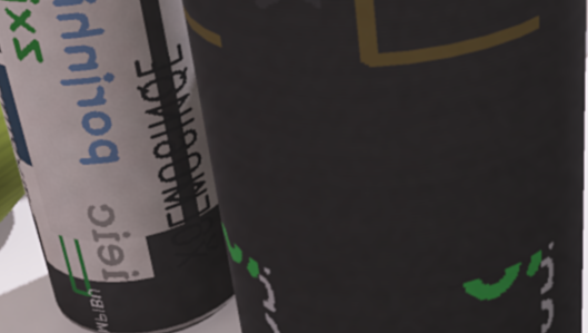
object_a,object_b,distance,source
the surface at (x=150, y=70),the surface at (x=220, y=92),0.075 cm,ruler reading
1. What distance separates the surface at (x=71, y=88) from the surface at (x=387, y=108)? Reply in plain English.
Just about 0.104 meters.
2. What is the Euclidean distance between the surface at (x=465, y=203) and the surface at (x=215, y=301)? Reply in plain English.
Just about 0.124 meters.
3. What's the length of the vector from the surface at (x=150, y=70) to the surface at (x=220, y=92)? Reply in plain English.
Roughly 0.075 meters. The 0.075 cm figure must have the wrong number or unit.
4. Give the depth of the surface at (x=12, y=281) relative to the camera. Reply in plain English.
It's 0.306 meters away.
